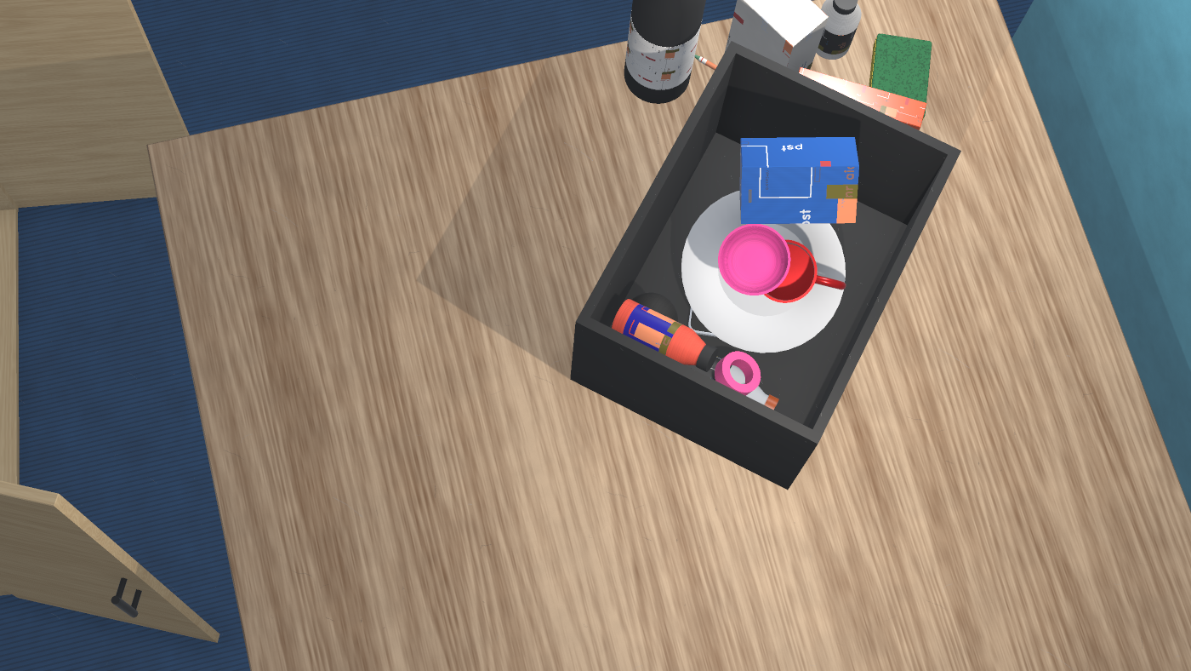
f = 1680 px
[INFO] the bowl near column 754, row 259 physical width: 8 centimetres
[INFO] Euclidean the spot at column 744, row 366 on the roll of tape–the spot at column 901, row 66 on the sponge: 48 centimetres
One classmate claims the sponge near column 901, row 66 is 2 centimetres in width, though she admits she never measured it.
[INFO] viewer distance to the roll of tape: 203 centimetres
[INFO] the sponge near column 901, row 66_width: 8 centimetres
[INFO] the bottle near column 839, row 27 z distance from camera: 216 centimetres
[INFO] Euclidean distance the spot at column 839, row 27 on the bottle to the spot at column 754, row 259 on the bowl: 38 centimetres
